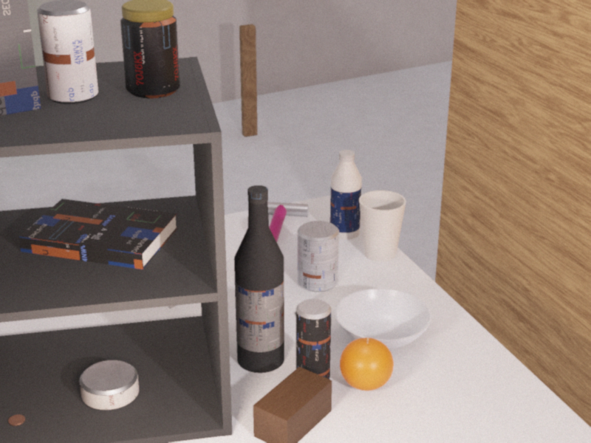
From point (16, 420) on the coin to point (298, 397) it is 0.4 m.
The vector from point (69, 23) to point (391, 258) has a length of 0.8 m.
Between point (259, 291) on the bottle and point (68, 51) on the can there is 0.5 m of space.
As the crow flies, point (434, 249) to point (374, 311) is 1.7 m.
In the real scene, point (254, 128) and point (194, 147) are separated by 2.8 m, point to point.
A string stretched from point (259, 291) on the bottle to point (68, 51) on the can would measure 0.5 m.
